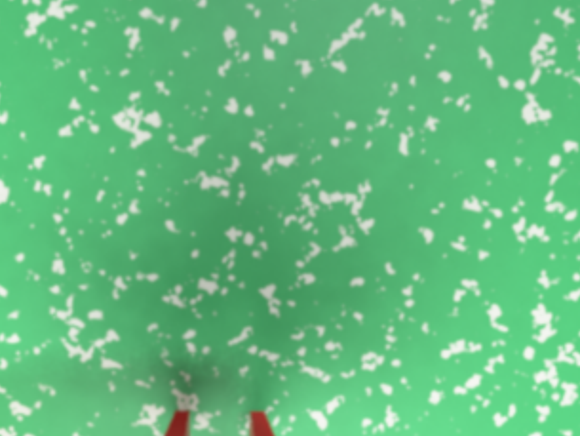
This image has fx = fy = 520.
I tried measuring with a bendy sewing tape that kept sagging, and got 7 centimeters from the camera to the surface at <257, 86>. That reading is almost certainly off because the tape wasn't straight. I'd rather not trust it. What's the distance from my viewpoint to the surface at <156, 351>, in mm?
138mm
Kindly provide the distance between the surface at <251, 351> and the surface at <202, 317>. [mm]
17mm
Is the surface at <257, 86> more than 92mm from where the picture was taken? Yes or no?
yes
